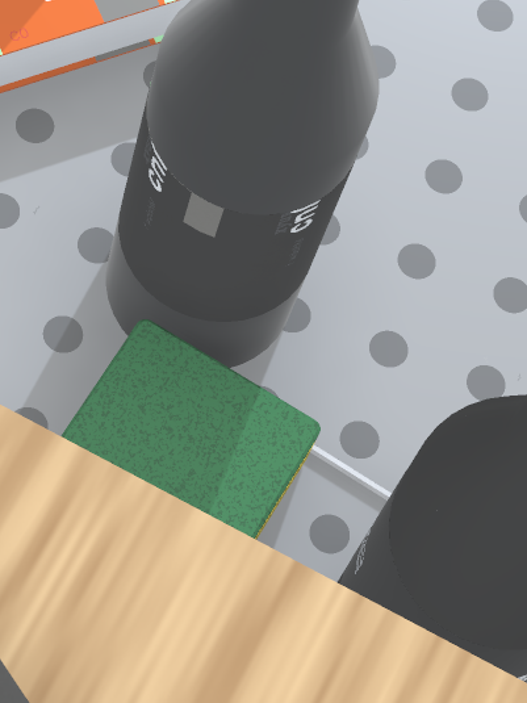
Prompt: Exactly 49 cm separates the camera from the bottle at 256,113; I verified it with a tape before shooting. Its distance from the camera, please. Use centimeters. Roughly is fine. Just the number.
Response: 49

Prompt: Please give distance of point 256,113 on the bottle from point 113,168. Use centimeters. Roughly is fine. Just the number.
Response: 13

